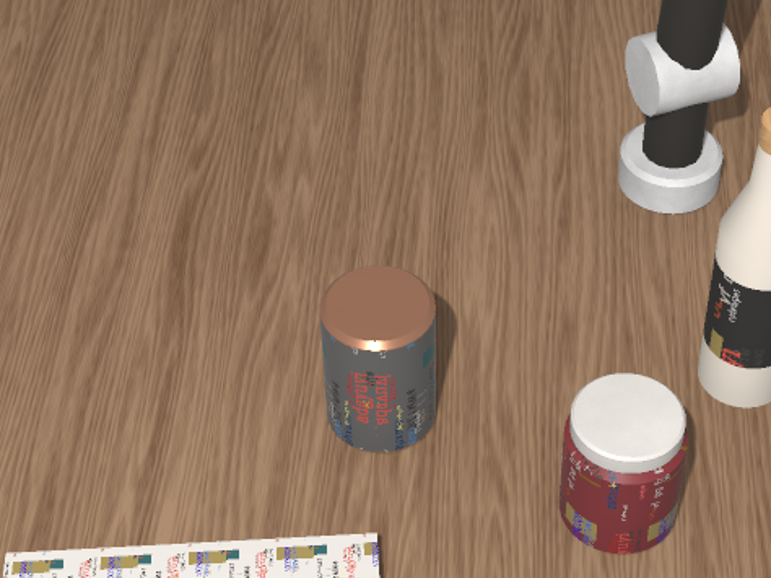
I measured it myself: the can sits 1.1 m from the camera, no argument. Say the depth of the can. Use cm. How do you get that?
Distance from the camera = 110.0 cm (from the question)
So the depth is 110.0 cm.
